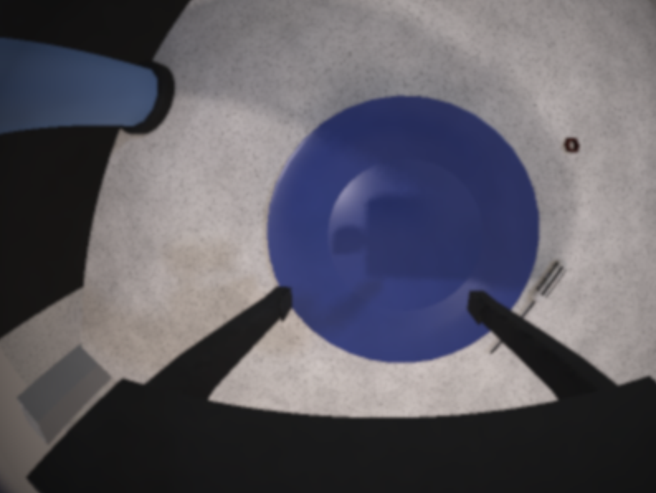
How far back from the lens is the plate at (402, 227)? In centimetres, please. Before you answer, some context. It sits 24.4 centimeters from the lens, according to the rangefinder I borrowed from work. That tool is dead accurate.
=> 24.4 centimeters
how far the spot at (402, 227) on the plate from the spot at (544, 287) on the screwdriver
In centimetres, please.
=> about 15.4 centimeters
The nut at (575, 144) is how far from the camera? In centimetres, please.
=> about 19.2 centimeters
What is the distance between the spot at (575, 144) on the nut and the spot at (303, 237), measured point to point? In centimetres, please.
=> about 27.1 centimeters
